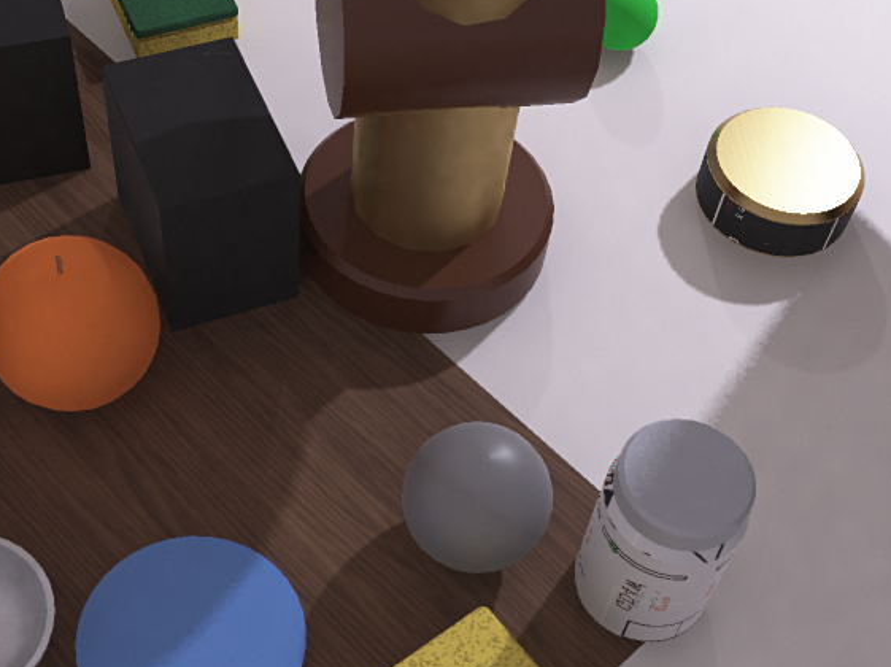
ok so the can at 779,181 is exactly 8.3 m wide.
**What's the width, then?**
It looks closer to 8.3 cm, so I'd double-check that 8.3 m.

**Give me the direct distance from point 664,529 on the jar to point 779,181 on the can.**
27.3 cm

